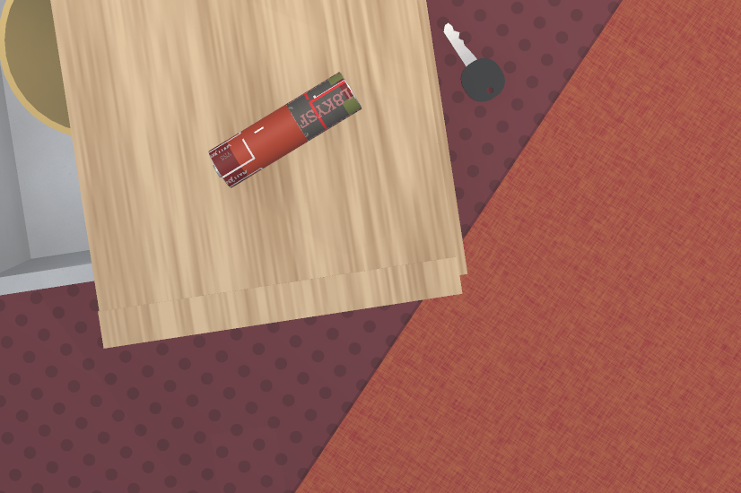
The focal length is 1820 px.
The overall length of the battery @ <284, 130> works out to 66 millimeters.
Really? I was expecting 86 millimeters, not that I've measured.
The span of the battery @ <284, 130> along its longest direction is 66 millimeters.
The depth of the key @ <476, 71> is 1103 millimeters.
